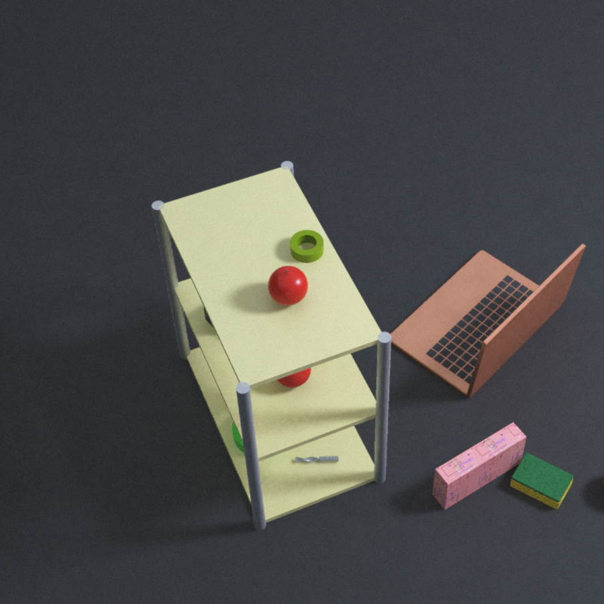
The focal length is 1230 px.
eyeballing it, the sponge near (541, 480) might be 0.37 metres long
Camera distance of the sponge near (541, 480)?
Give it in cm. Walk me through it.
Real span: about 9.7 cm
Edge pixels: (516, 468), (566, 493)
Span in pixels = sqrt((566 - 516)^2 + (493 - 468)^2) = 56 px
Distance from the camera = focal length * real span / span in pixels = 1230 * 9.7 / 56 = 213.1 cm
